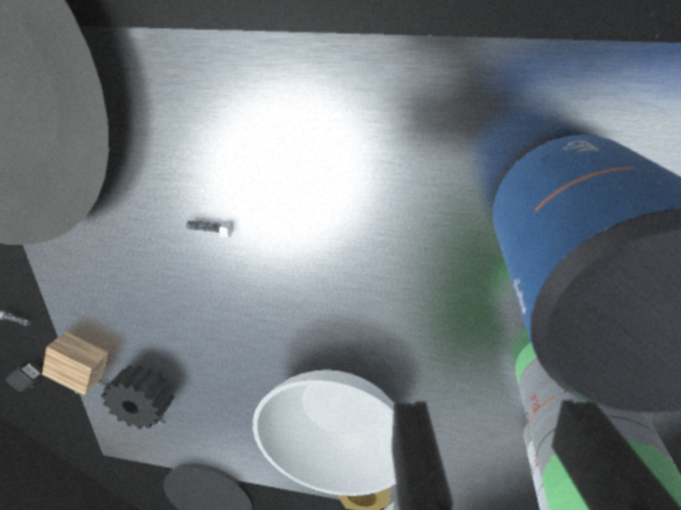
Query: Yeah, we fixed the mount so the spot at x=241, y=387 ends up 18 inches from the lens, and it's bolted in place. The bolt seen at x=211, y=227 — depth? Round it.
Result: 14 inches
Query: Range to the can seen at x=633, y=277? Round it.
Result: 6 inches
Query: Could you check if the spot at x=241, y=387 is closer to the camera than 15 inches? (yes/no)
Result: no
